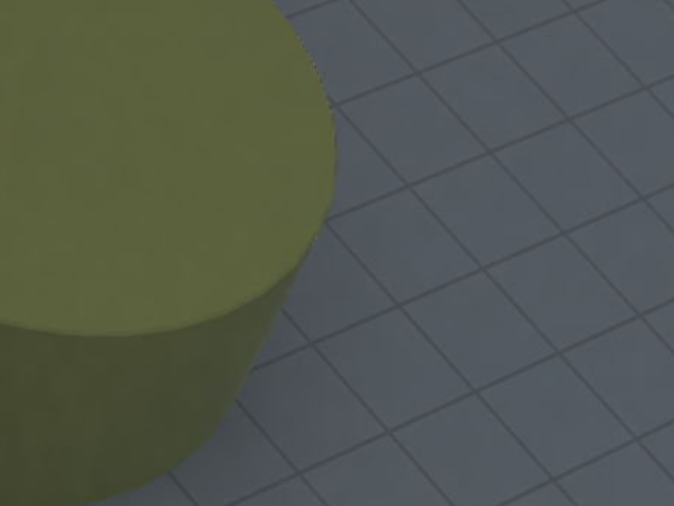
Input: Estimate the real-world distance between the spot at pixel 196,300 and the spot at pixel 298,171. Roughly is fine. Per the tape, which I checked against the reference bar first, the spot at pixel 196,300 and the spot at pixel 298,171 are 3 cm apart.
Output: 3 cm
